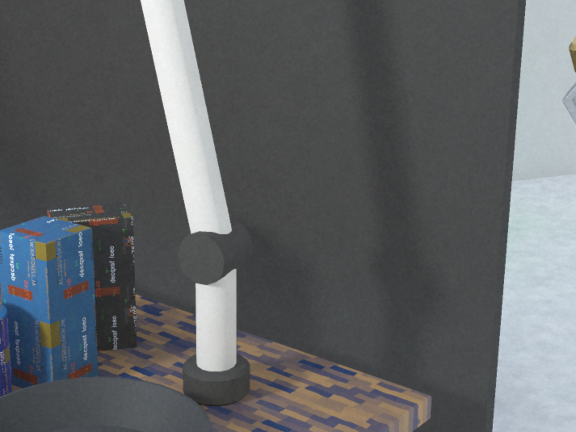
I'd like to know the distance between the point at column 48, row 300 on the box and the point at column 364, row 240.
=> 41.3 cm or so.
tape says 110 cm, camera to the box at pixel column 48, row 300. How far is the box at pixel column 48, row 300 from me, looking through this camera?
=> That's given as 110 cm.
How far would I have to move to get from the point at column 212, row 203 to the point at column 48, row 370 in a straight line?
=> I get 27.1 cm.
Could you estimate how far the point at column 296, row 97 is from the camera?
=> 134.6 cm from the camera.
